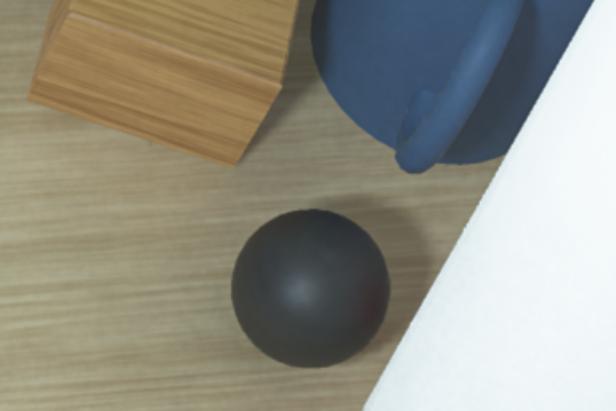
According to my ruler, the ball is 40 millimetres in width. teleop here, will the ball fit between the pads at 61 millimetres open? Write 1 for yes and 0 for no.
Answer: 1
